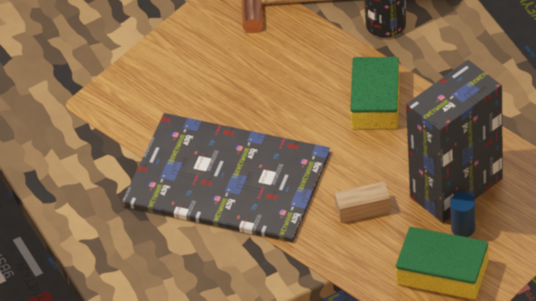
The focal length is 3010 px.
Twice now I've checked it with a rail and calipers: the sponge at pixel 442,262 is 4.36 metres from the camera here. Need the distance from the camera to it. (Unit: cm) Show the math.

Distance = 436.0 cm (as stated)
There's nothing to calculate: the depth is 436.0 cm.
